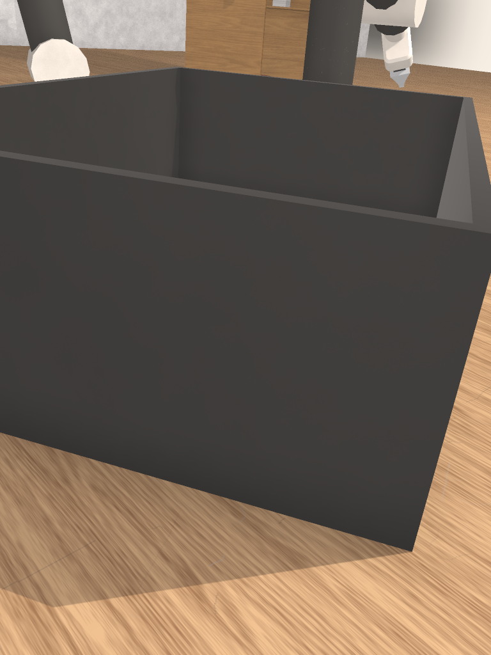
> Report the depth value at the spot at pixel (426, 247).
23.8 cm.
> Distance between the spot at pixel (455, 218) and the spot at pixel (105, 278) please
21.4 cm.
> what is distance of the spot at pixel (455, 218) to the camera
36.3 cm.
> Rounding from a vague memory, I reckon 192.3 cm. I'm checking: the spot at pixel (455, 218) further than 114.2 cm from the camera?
No.
